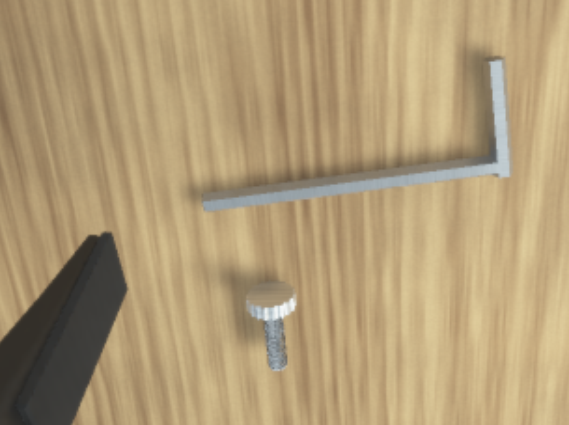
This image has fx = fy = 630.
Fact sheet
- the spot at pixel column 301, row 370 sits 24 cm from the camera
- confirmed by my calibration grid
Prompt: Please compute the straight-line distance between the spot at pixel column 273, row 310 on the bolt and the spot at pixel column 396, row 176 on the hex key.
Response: About 5.9 cm

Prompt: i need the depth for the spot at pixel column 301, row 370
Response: 24 cm

